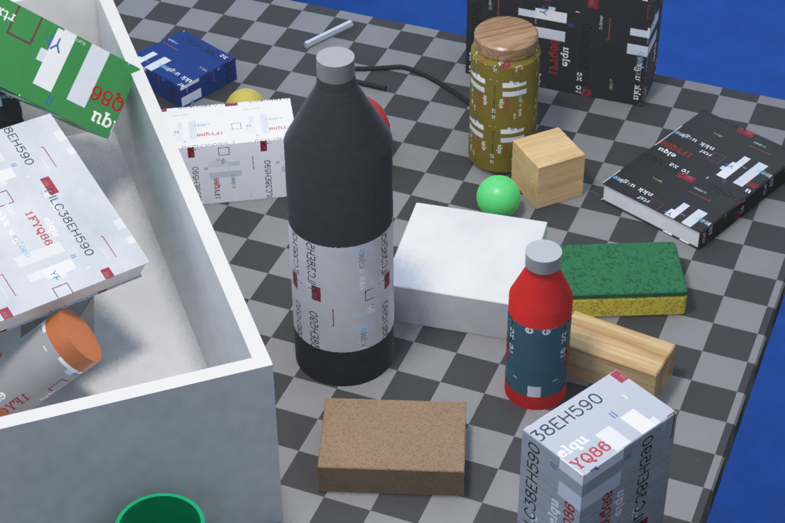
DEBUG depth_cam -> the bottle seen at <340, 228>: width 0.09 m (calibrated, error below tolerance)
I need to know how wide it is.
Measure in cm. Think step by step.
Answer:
Real size = 9.0 cm, as given
No estimate is needed, so the answer is 9.0 cm.
